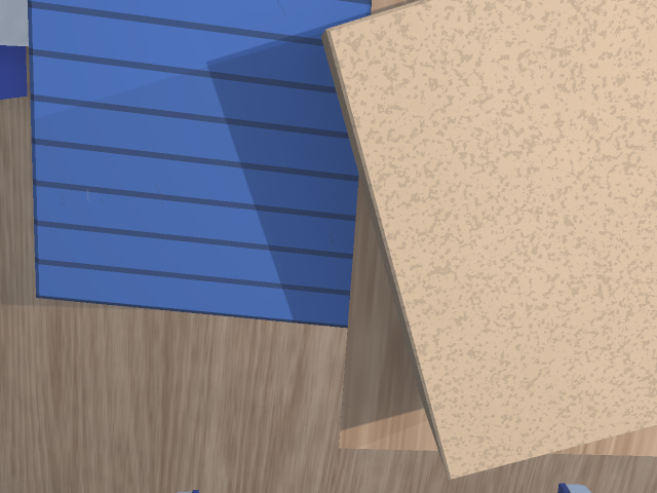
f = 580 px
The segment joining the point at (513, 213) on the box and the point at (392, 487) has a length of 100.2 cm.
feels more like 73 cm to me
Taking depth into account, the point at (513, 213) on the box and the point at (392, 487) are 100.2 cm apart.
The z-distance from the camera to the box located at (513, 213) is 14.2 cm.
